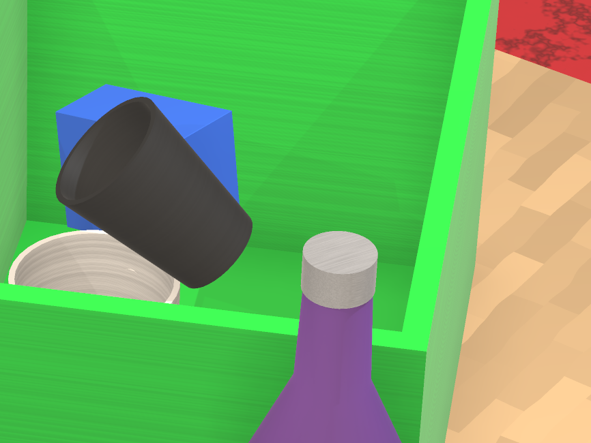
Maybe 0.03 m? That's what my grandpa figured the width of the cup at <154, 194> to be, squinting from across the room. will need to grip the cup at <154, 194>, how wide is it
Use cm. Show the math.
Distance from the camera ≈ 164.5 cm
Opposite edges: (126, 246), (191, 148)
Apparent size = √((191 − 126)² + (246 − 148)²) = 118 px
Focal length ≈ 3470 px
Actual size = distance from the camera × apparent size / focal length = 164.5 × 118 / 3470 = 5.6 cm
